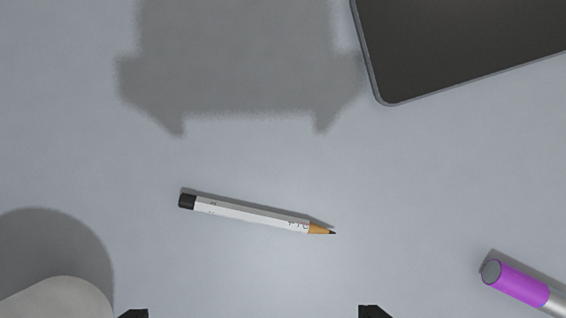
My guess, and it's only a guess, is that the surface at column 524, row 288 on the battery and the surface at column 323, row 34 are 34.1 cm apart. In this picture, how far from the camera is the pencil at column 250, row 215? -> 24.7 cm
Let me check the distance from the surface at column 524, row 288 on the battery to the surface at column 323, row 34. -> 20.8 cm
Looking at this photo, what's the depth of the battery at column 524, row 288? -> 25.2 cm
